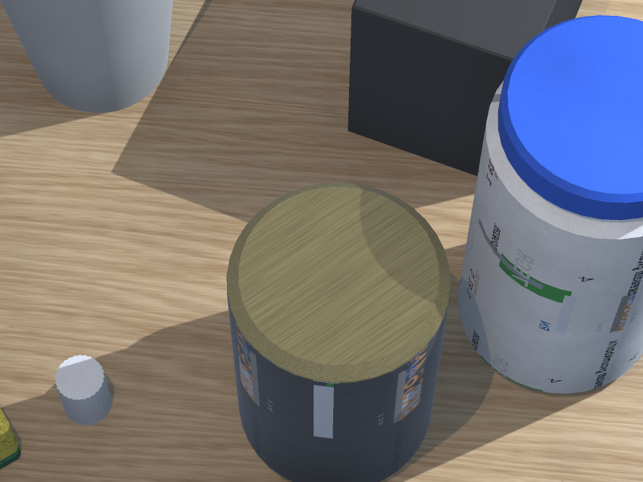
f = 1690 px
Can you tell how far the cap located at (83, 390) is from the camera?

62.5 cm

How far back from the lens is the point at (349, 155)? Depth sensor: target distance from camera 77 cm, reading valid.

77 cm

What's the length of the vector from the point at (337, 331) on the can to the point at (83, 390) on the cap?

13.9 cm

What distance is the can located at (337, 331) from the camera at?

59.5 cm

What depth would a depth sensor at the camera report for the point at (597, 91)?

59.1 cm

